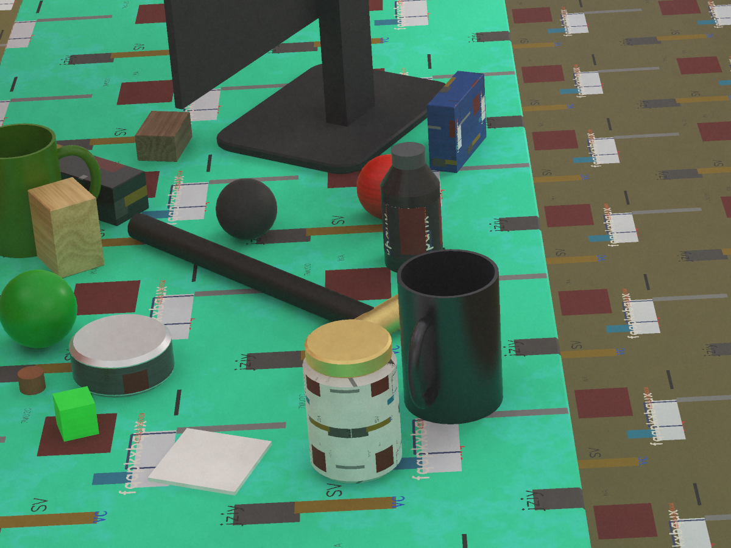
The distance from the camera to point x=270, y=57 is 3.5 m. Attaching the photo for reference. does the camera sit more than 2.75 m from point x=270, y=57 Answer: yes
